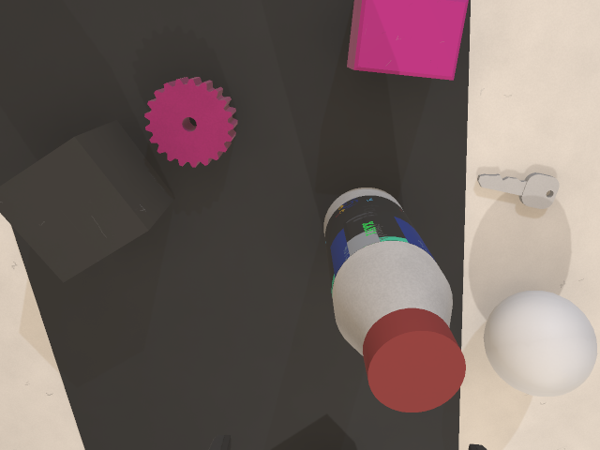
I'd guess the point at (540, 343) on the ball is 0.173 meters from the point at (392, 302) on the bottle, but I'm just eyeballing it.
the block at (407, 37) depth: 0.195 meters
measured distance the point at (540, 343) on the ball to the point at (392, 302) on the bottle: 0.122 meters
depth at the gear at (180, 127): 0.228 meters
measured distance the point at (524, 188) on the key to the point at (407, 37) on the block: 0.113 meters
